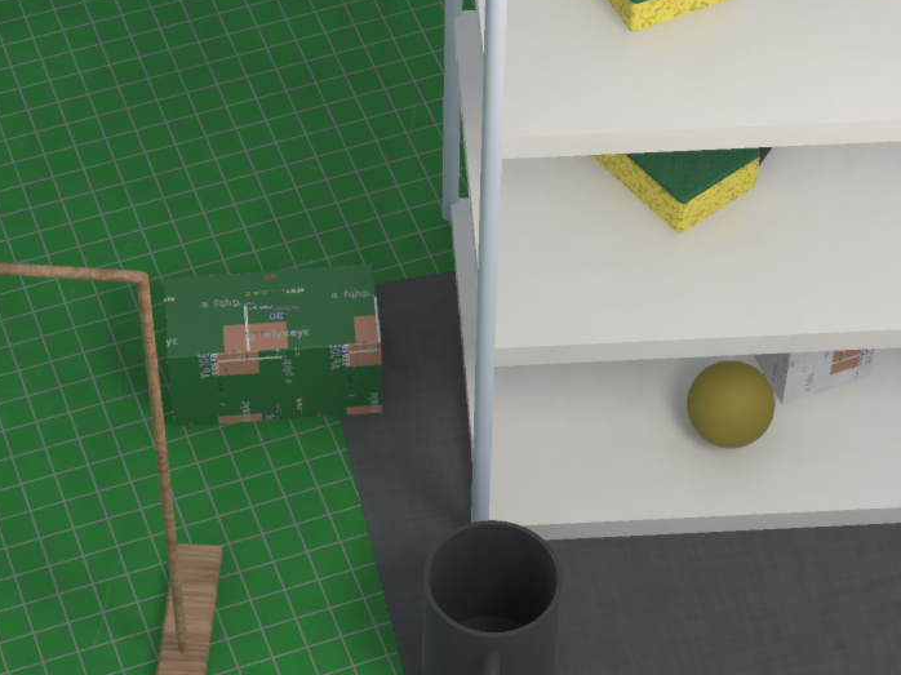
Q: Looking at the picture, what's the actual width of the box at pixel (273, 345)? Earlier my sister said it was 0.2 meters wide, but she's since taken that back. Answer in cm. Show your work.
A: Depth ≈ 193.6 cm
Edge pixels: (166, 352), (380, 338)
Span in pixels = √((380 − 166)² + (352 − 338)²) = 214 px
Focal length ≈ 3010 px
Physical span = depth × span in pixels ÷ focal length = 193.6 × 214 ÷ 3010 = 13.8 cm
